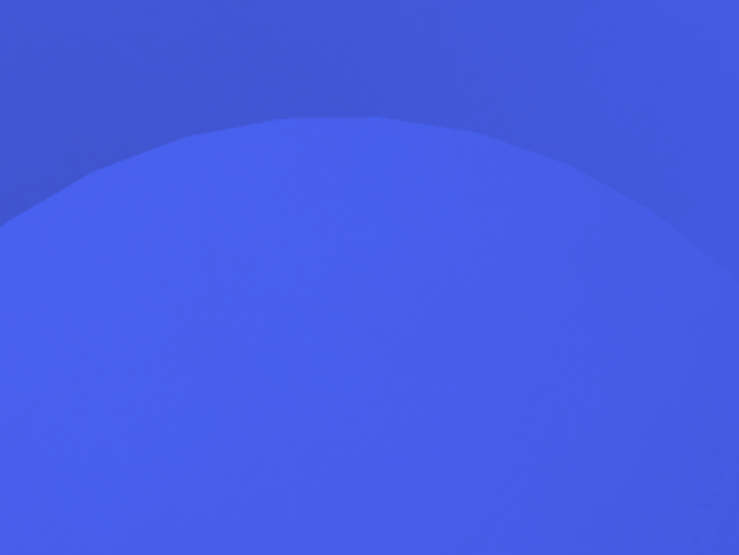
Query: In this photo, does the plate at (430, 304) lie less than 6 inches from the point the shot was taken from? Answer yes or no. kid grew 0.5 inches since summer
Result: yes
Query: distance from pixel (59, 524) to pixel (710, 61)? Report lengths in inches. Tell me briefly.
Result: roughly 3 inches
